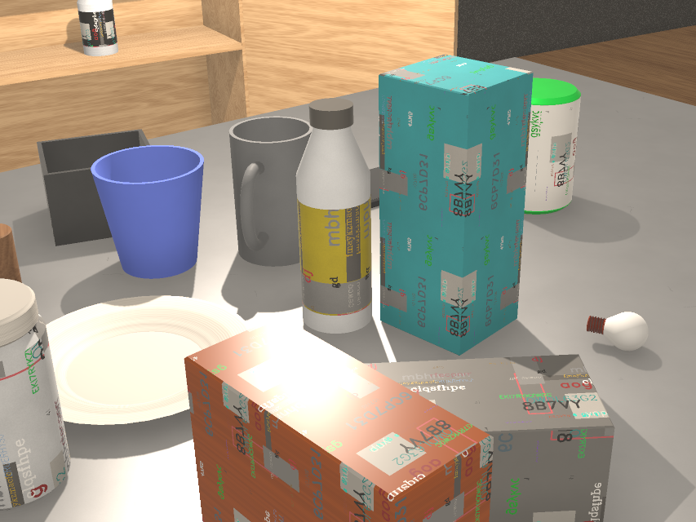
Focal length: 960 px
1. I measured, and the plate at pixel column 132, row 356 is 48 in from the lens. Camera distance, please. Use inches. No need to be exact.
48
